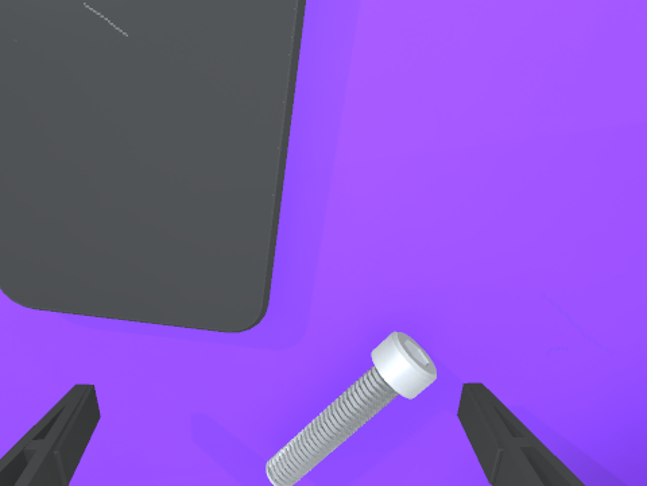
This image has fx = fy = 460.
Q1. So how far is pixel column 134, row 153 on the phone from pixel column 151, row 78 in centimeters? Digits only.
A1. 1.6

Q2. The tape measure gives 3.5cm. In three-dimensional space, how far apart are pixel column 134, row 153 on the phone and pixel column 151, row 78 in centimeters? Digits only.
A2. 3.5

